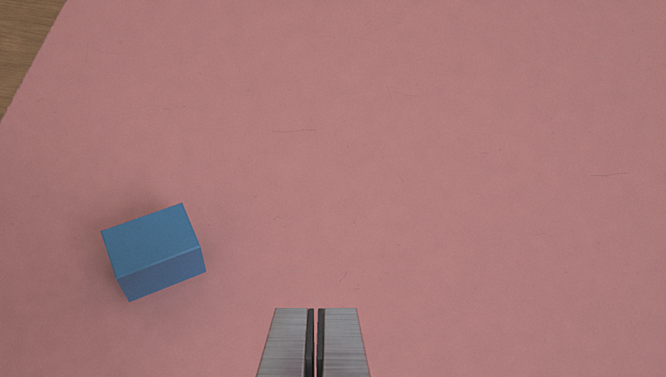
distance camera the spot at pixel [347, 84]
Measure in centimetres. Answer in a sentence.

I'd estimate 28.2 cm.

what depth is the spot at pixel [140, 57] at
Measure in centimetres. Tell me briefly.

About 27.8 cm.

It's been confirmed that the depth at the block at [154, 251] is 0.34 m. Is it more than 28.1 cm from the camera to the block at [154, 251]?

yes

